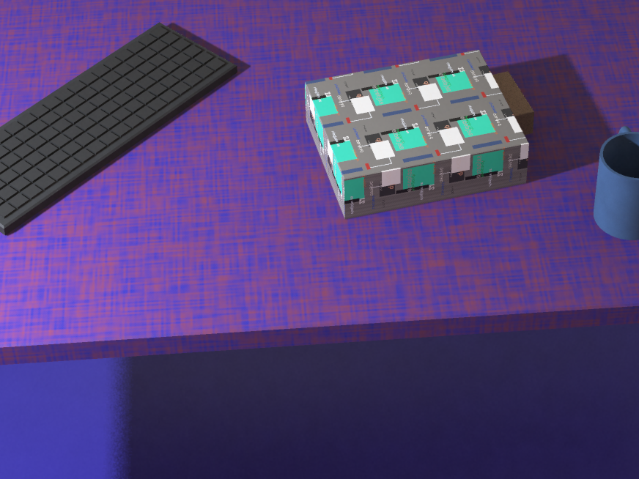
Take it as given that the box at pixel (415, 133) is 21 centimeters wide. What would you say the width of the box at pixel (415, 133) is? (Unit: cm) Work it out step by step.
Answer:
Actual size = 21.0 cm (as stated)
No estimate is needed, so the answer is 21.0 cm.
